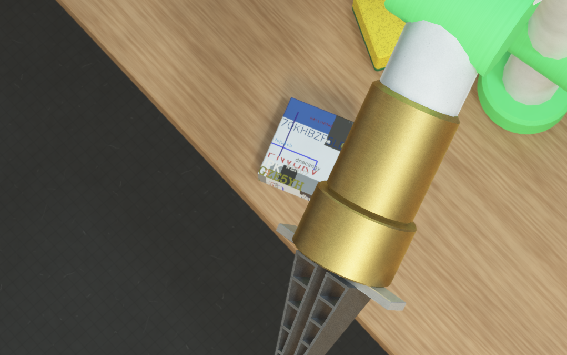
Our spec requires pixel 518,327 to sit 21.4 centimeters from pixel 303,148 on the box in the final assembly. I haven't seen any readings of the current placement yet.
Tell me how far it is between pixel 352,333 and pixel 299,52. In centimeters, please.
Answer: 96.2
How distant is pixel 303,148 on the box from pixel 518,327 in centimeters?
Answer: 25.8
